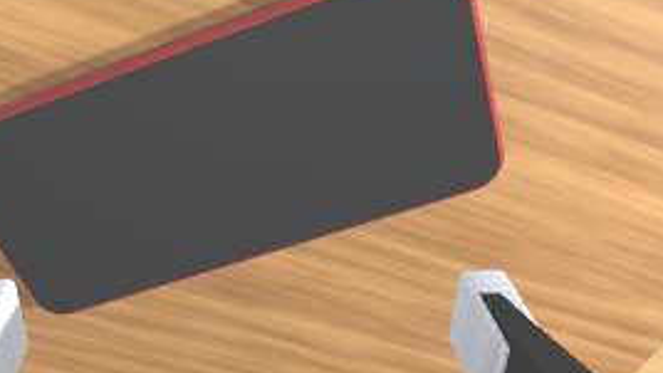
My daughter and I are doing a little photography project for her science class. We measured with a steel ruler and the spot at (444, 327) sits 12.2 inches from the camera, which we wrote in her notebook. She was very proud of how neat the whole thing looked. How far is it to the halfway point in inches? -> 6.1 inches
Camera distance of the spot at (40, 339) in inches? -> approx. 10.8 inches
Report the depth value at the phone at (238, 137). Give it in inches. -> approx. 8.8 inches
